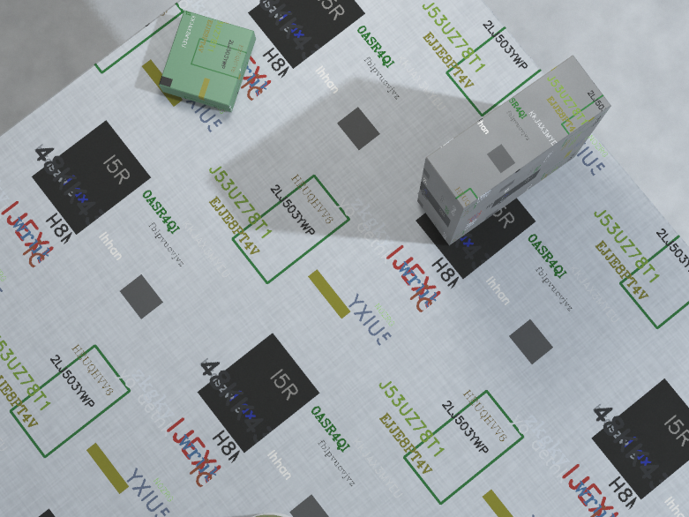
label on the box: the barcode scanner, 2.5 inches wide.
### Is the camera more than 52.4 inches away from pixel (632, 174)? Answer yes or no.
Yes

